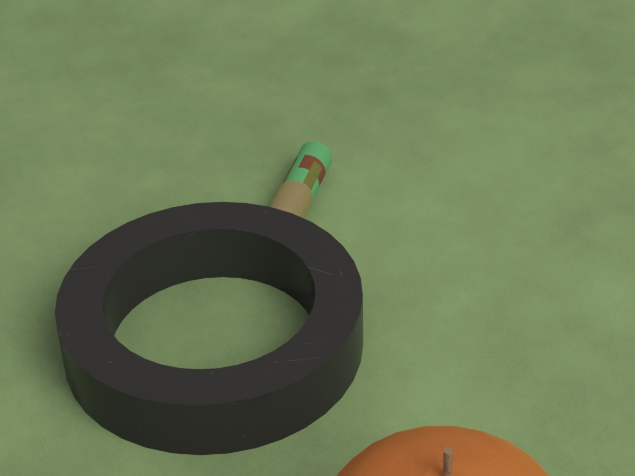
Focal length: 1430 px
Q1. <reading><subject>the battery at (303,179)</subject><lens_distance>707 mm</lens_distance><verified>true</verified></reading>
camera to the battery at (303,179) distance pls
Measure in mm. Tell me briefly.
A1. Using the given value, 707 mm.

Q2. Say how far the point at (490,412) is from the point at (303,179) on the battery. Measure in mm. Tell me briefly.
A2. Straight line: 166 mm.

